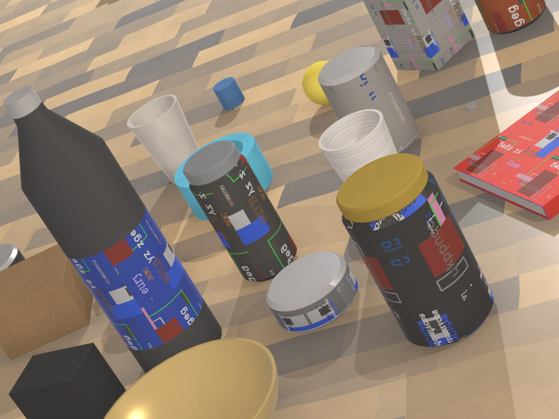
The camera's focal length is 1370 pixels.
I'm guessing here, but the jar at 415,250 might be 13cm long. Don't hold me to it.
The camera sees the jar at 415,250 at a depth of 111cm.
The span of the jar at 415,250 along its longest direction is 17cm.
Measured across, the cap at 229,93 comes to 3cm.
